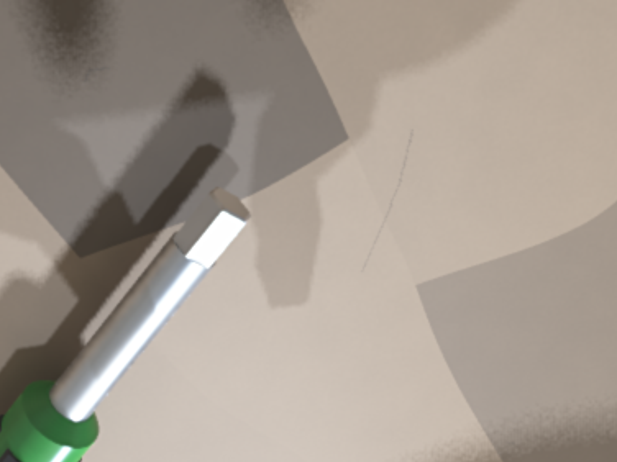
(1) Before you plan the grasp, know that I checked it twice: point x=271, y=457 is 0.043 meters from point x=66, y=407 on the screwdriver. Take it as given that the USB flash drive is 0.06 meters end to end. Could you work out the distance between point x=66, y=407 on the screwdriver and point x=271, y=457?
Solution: 0.043 meters
